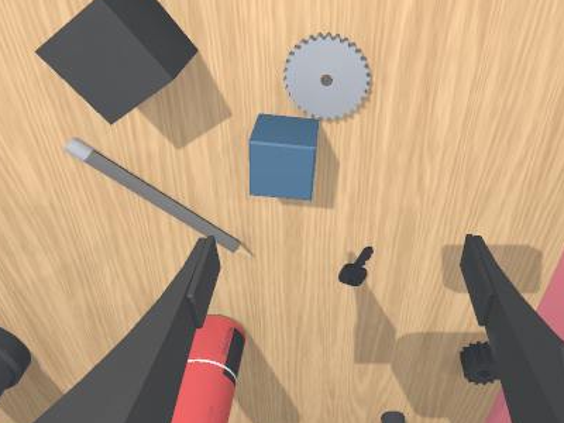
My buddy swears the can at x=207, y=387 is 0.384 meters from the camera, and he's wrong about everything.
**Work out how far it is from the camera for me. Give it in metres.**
0.349 meters

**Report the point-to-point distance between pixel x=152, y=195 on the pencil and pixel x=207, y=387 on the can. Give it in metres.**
0.149 meters

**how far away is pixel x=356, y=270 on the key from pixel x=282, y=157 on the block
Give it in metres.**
0.135 meters

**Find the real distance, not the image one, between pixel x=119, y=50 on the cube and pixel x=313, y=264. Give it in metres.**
0.206 meters

